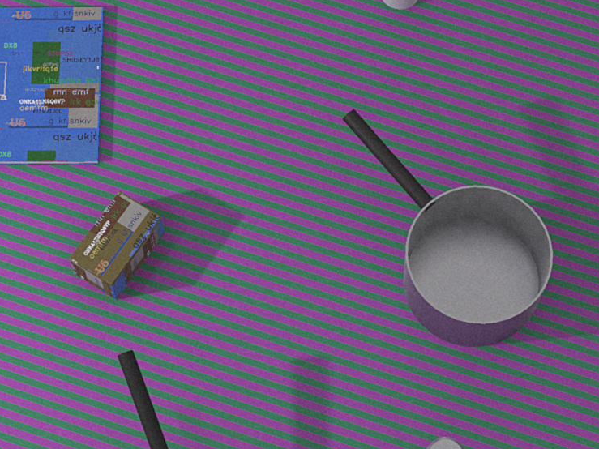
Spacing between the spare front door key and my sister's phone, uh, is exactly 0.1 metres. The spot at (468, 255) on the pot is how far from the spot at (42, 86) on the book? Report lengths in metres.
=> 0.67 metres
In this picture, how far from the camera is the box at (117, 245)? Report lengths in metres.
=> 2.64 metres
